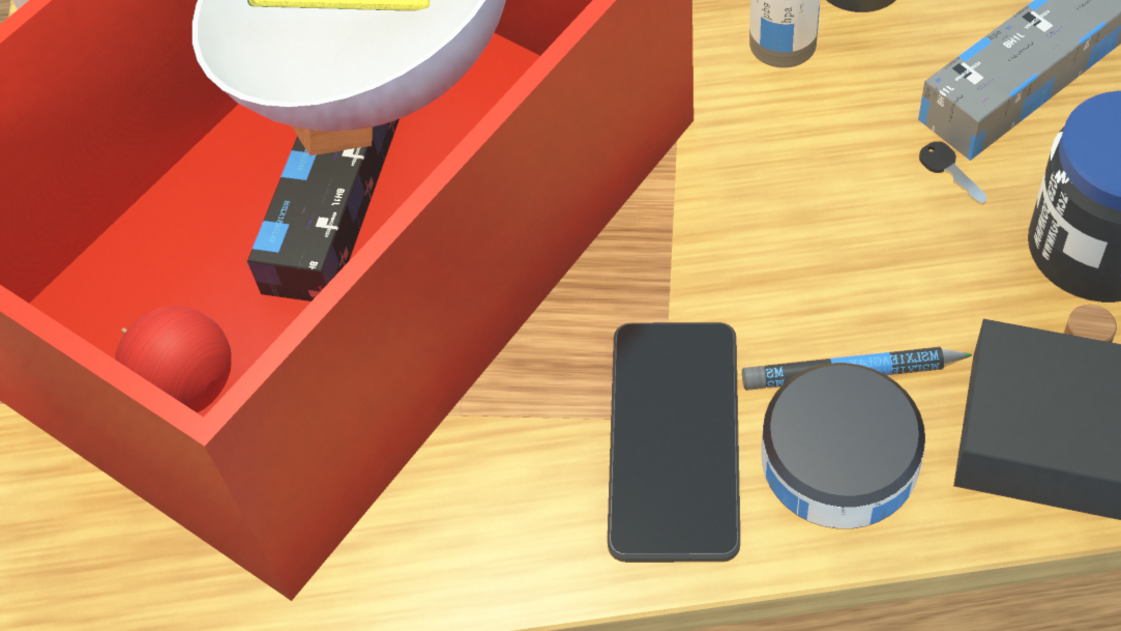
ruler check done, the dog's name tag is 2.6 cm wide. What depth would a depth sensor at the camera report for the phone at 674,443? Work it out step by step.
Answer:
Actual span ≈ 6.9 cm
Edge pixels: (610, 442), (738, 442)
Span in the image = 738 − 610 = 128 px
Focal length ≈ 1570 px
Depth = focal length × actual span / span in the image = 1570 × 6.9 / 128 = 84.6 cm
